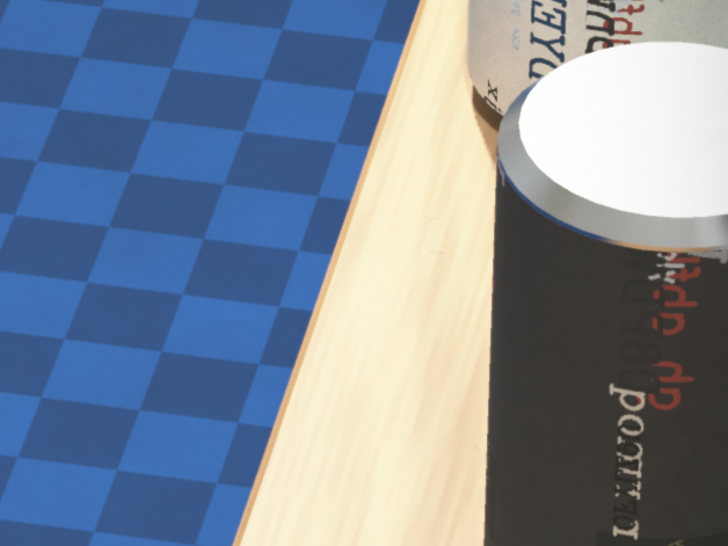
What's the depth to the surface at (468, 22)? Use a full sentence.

In camera coordinates, the surface at (468, 22) has a depth of 1.39 m.

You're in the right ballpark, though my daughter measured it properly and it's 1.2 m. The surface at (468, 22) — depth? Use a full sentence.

Measured from the camera, the surface at (468, 22) is 1.2 m away.

